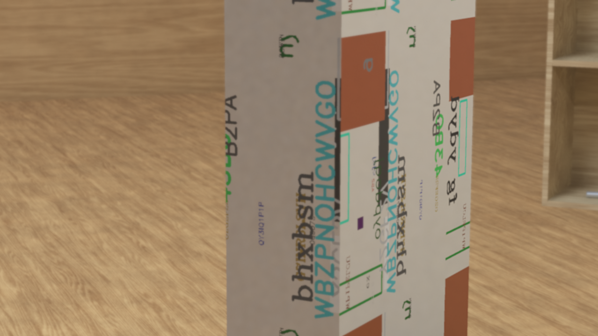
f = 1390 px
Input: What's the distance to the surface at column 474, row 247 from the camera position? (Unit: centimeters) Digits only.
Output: 207.1
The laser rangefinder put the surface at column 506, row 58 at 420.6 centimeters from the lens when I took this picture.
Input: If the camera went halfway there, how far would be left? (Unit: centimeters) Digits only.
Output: 210.3
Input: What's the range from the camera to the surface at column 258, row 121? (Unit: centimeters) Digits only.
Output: 41
